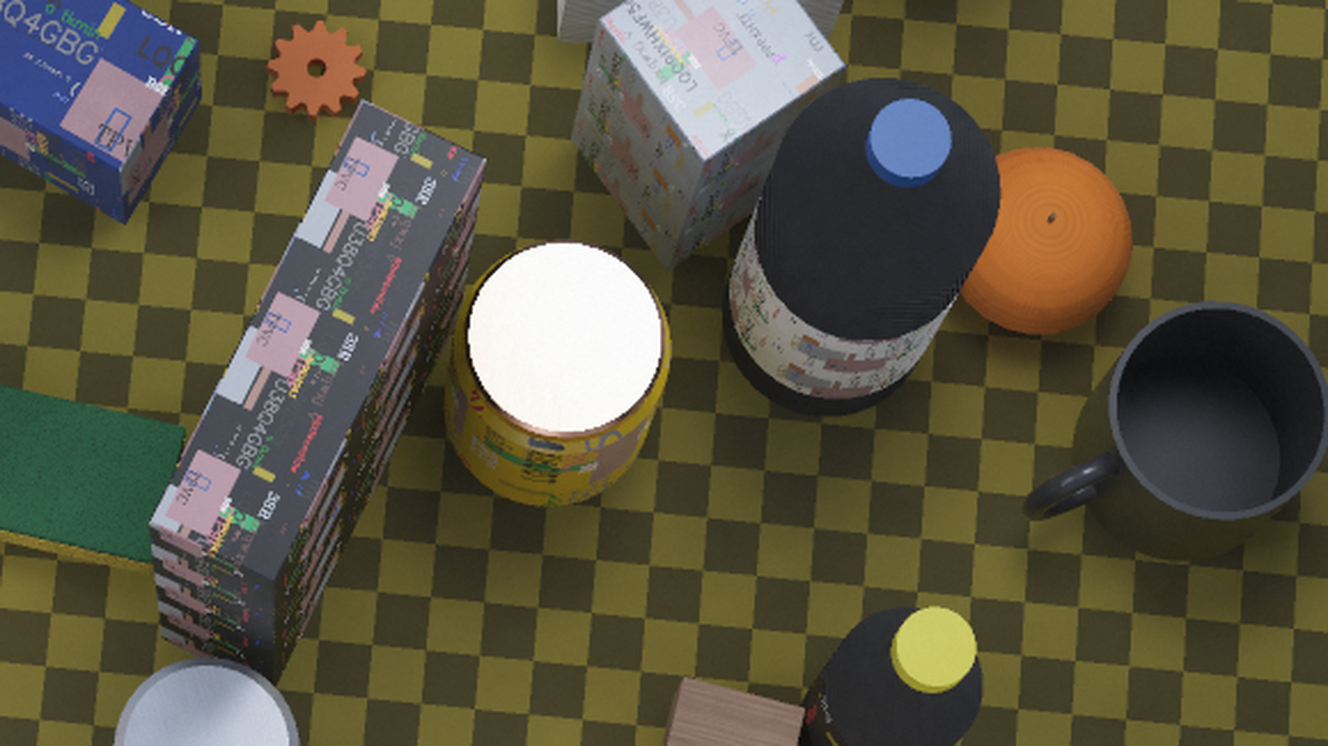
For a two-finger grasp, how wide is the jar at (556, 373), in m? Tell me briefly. Measured across, the jar at (556, 373) comes to 0.08 meters.
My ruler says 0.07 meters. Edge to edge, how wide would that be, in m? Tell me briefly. For the jar at (556, 373), the width is 0.07 meters.
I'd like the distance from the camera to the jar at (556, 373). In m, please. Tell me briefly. The jar at (556, 373) sits 1.75 meters from the camera.
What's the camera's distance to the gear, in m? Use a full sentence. The gear has a depth from the camera of 1.89 meters.
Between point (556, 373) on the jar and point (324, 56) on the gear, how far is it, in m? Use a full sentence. The direct distance between point (324, 56) on the gear and point (556, 373) on the jar works out to 0.19 meters.
